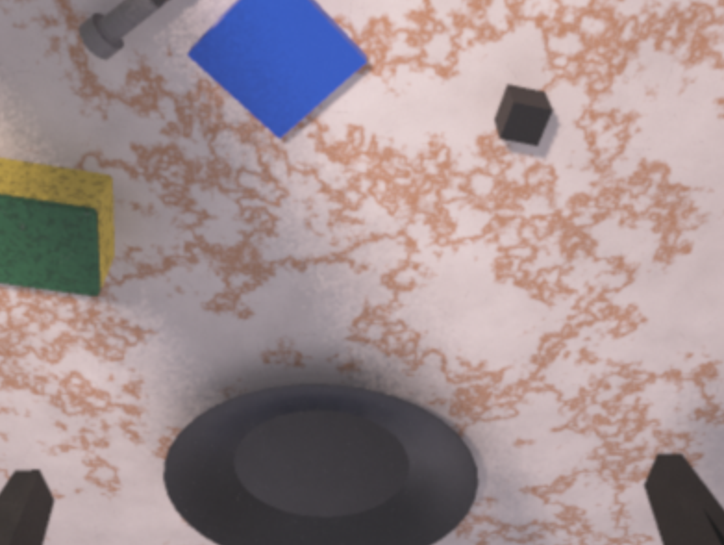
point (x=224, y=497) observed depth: 57.3 centimetres
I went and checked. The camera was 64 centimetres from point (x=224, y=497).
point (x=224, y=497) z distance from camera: 64 centimetres
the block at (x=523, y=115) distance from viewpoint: 40.1 centimetres
